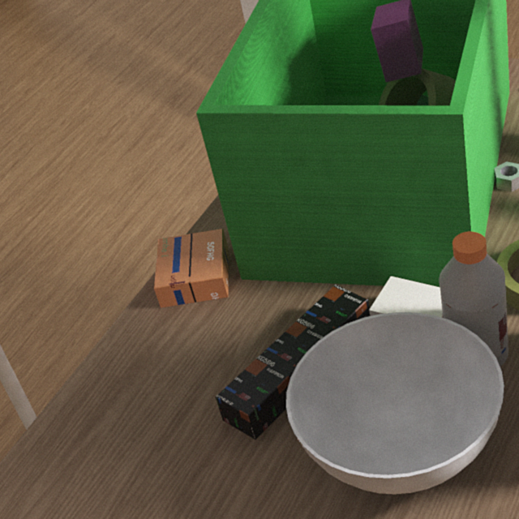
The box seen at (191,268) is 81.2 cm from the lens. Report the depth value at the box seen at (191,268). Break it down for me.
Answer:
Distance ~ 81.2 cm (as stated)
There's nothing to calculate: the depth is 81.2 cm.
